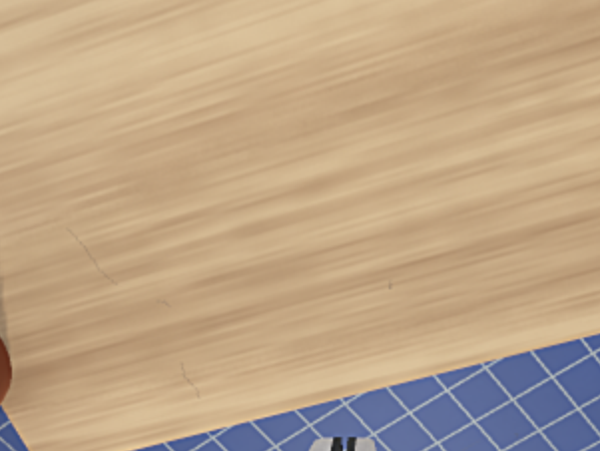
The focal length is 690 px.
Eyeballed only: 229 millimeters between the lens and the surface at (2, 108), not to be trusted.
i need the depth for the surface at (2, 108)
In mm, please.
222
